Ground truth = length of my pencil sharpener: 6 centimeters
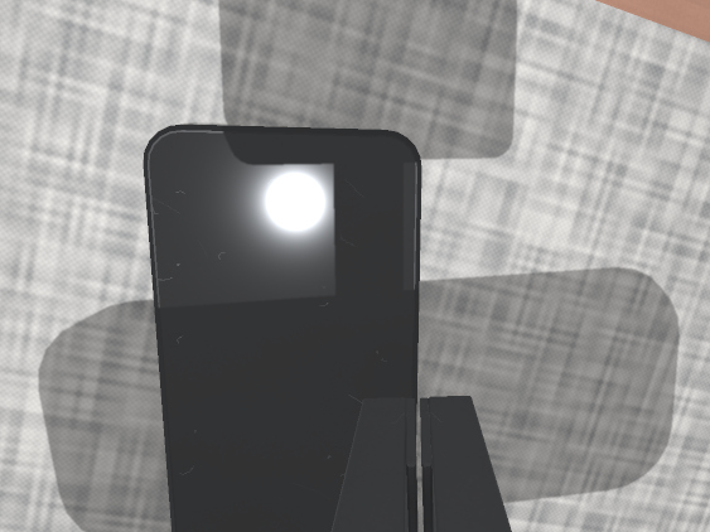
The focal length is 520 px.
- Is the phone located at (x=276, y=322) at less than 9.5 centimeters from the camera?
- No.
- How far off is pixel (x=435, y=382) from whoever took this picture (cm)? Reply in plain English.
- I'd say 16.1 centimeters.
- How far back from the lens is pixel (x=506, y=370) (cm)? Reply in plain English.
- 16.1 centimeters.
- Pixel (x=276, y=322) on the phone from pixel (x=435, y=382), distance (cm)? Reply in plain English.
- approx 5.3 centimeters
